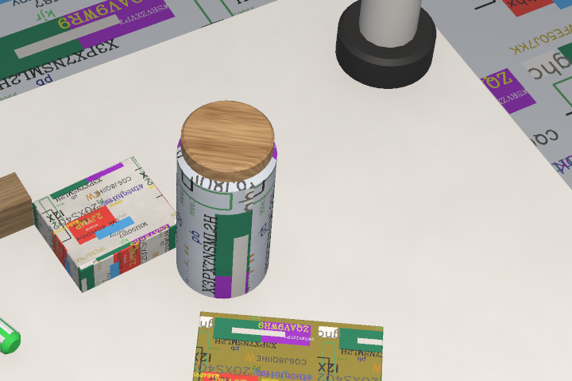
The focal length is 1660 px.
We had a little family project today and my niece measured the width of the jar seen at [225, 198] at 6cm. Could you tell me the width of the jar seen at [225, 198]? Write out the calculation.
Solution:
Actual span ≈ 6.0 cm, as given
So the width is 6.0 cm.
